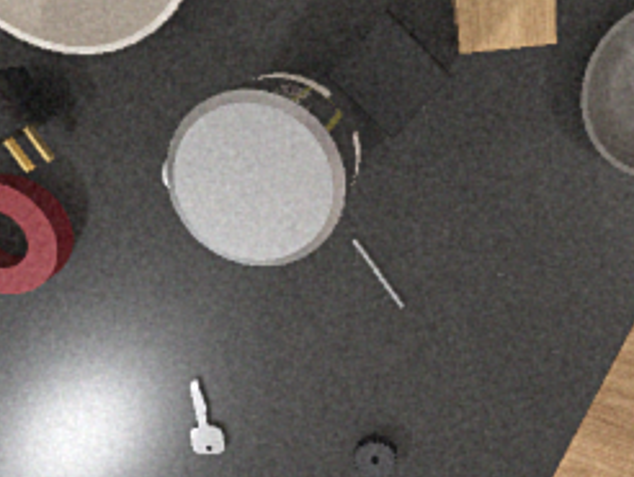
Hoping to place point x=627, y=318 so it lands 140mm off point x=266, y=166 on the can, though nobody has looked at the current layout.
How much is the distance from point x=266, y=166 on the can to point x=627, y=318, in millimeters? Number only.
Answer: 244
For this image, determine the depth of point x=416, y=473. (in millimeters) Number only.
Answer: 438
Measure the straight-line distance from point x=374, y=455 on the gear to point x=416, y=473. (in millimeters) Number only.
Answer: 35
